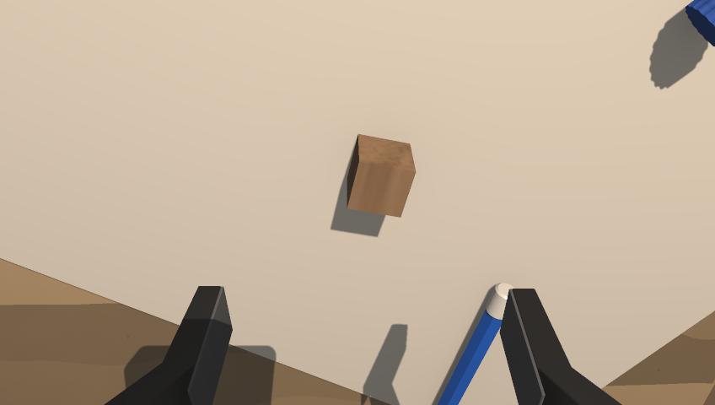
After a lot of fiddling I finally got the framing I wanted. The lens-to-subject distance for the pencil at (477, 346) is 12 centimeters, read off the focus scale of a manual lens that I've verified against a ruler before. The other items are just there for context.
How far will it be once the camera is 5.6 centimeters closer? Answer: 6.4 centimeters.
